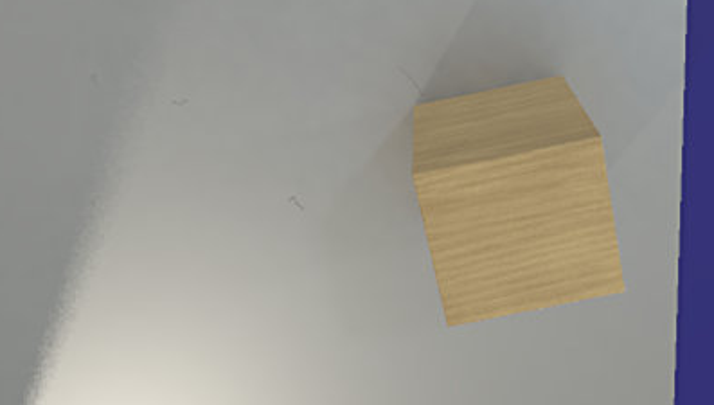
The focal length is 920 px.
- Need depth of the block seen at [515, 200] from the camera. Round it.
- 21 cm
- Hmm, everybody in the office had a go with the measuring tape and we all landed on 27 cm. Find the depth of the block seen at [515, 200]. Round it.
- 27 cm
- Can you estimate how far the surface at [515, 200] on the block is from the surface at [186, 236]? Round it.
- 15 cm
